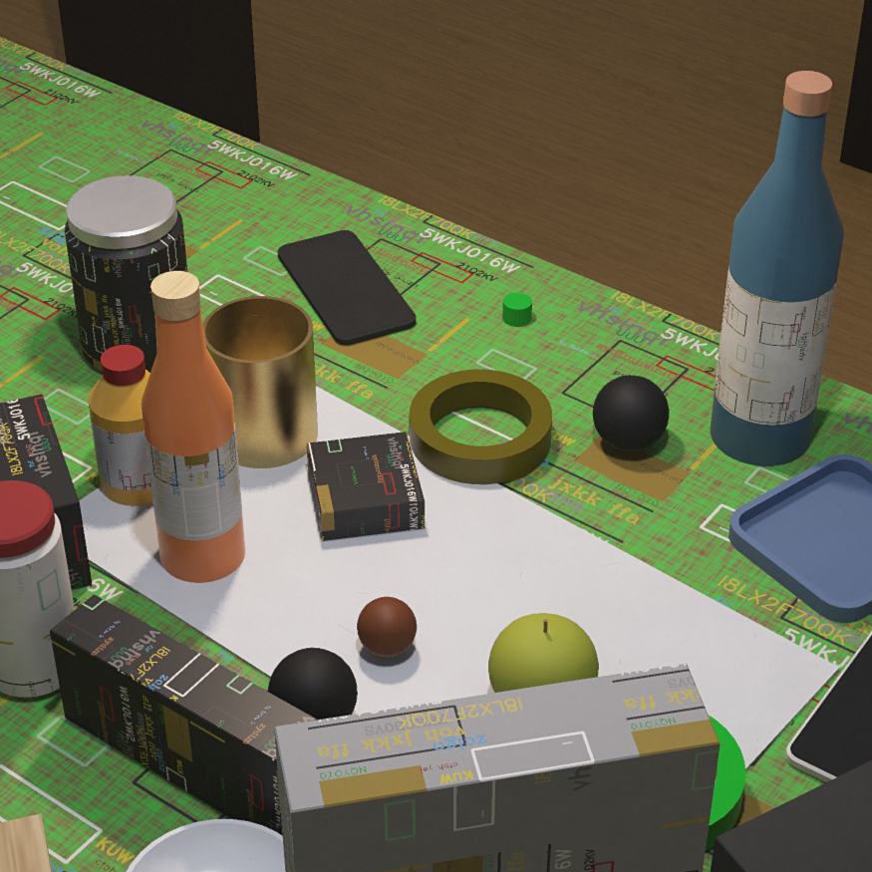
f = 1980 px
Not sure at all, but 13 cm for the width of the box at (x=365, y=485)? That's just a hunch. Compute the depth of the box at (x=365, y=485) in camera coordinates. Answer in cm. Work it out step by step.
Actual size ≈ 7.5 cm
Edge pixels: (312, 492), (417, 479)
Size in the image = √((417 - 312)² + (492 - 479)²) = 106 px
Depth = focal length · actual size / size in the image = 1980 · 7.5 / 106 = 140.1 cm
